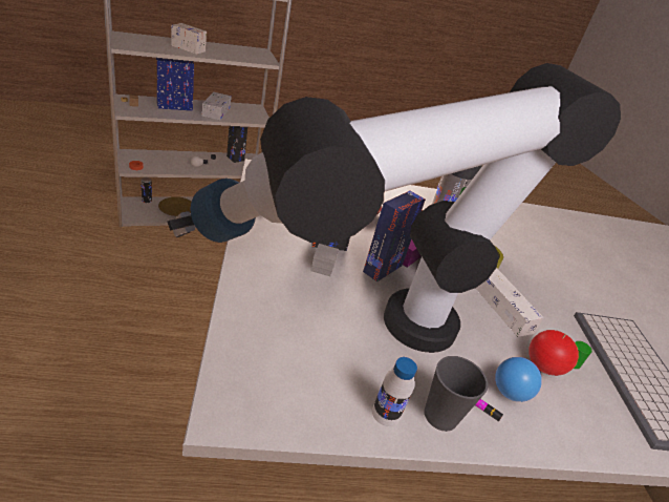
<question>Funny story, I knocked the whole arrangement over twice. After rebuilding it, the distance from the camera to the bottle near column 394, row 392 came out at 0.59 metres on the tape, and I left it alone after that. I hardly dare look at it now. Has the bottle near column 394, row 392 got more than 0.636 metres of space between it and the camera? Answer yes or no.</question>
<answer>no</answer>
